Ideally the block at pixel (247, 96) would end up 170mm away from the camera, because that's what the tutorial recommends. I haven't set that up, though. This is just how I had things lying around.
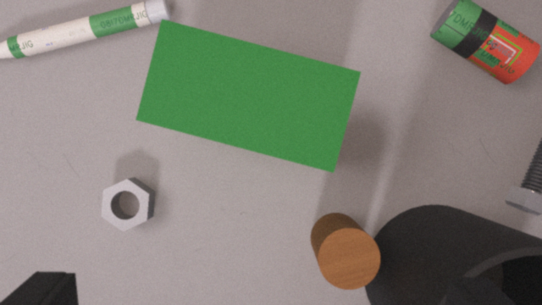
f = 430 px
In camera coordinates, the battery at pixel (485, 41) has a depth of 225mm.
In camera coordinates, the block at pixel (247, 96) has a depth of 183mm.
